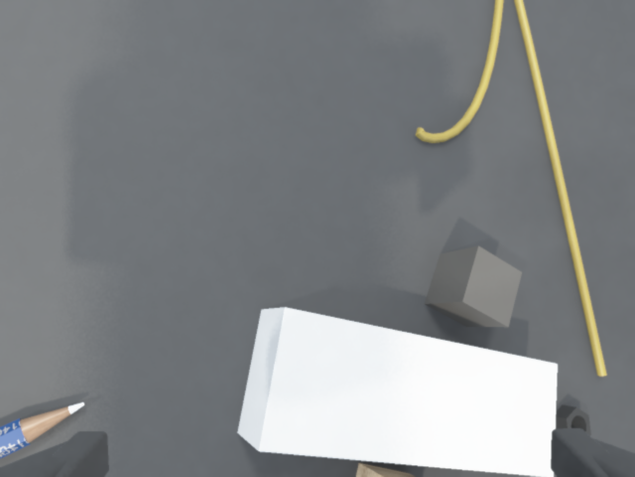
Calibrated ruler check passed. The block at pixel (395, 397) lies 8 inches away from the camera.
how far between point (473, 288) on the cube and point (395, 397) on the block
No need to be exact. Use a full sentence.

The direct distance between point (473, 288) on the cube and point (395, 397) on the block works out to 3 inches.

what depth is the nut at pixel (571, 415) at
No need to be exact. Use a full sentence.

The nut at pixel (571, 415) has a depth from the camera of 11 inches.

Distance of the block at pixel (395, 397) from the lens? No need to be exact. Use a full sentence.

The z-distance from the camera to the block at pixel (395, 397) is 8 inches.

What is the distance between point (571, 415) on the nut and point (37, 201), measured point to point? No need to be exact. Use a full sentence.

Between point (571, 415) on the nut and point (37, 201), the distance is 12 inches.

